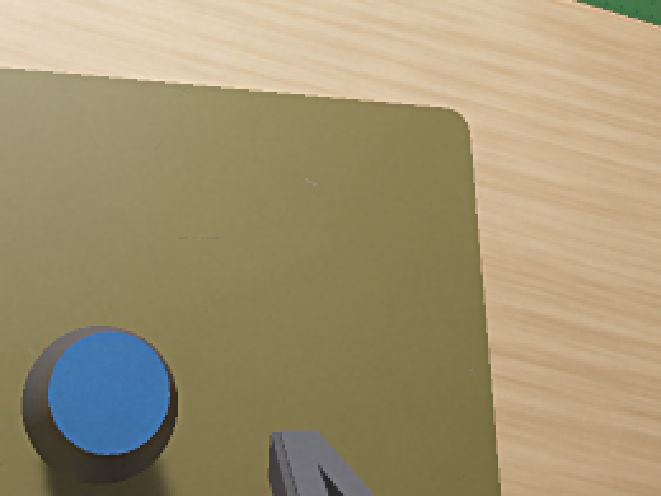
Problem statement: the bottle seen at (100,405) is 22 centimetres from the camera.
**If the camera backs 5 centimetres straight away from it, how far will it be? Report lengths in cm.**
That would be 27 centimetres.

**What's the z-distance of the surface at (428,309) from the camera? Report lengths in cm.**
That's 46.8 centimetres.

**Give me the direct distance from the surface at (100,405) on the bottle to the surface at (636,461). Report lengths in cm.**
I get 37.4 centimetres.

